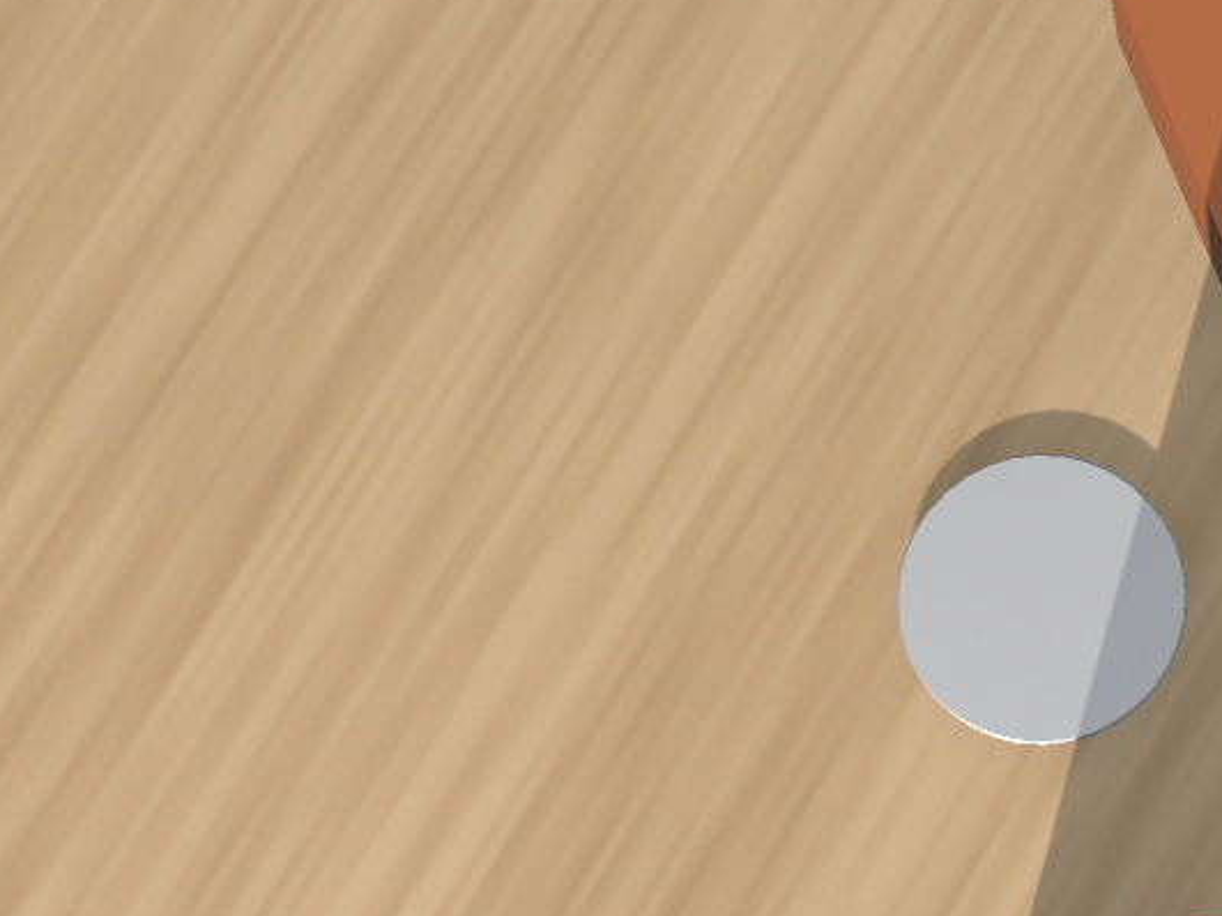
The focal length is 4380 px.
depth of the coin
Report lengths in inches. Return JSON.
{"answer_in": 15.2}
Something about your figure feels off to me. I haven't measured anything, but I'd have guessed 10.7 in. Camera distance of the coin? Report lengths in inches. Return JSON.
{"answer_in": 15.2}
